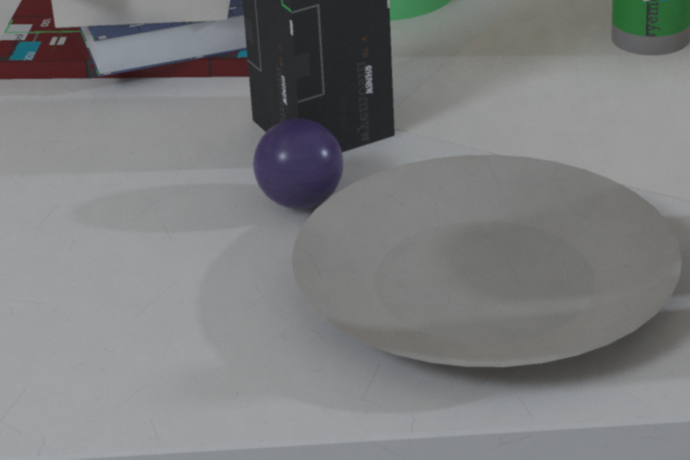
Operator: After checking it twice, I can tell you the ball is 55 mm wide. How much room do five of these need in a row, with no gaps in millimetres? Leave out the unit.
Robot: 275
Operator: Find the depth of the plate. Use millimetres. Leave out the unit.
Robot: 1004
